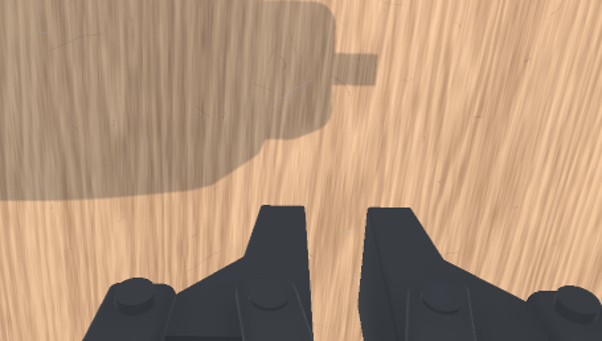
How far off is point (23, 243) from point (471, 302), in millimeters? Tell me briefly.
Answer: Between point (471, 302) and point (23, 243), the distance is 194 millimeters.
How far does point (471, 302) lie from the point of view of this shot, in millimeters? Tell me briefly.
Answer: The range from the camera to point (471, 302) is 74 millimeters.
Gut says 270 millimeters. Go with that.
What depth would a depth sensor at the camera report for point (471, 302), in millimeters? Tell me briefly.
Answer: Point (471, 302) sits 74 millimeters from the camera.
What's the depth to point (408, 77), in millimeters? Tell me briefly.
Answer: Along the camera's viewing axis, point (408, 77) is 195 millimeters out.
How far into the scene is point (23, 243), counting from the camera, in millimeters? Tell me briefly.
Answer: The depth of point (23, 243) is 223 millimeters.
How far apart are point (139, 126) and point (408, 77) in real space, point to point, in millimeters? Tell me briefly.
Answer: As the crow flies, point (139, 126) to point (408, 77) is 91 millimeters.
